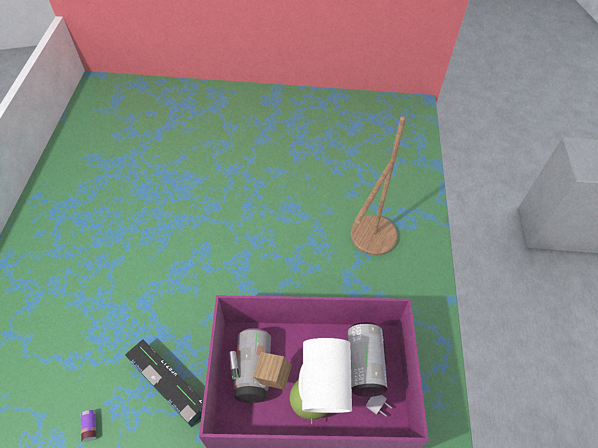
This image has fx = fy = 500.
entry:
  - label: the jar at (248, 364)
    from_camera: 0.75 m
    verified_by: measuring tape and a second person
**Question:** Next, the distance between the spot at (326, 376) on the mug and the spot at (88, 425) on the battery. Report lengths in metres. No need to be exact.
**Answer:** ~0.37 m.

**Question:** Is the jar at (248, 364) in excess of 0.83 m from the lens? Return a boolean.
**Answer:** False

